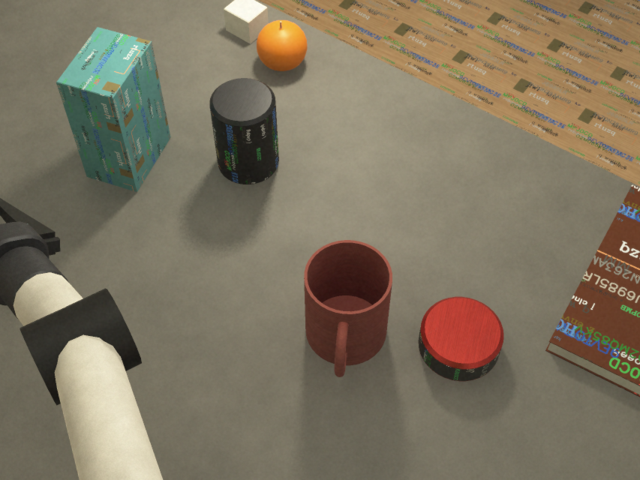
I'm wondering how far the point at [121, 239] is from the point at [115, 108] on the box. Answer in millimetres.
159 mm.
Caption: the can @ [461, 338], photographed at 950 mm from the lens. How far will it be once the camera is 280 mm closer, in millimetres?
670 mm.
